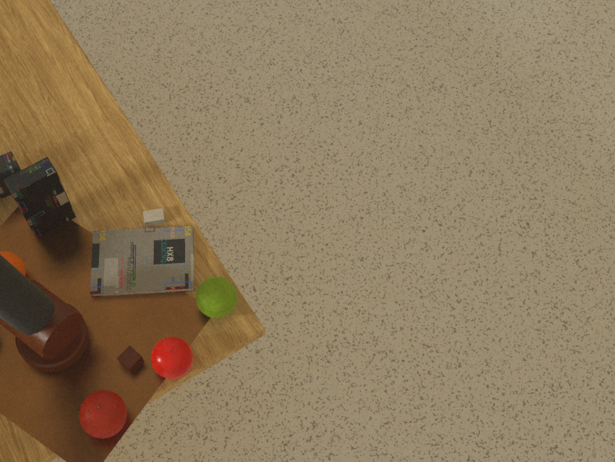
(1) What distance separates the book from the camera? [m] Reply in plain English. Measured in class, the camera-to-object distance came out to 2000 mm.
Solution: The depth is 2 meters.
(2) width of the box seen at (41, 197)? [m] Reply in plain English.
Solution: 0.11 meters wide.
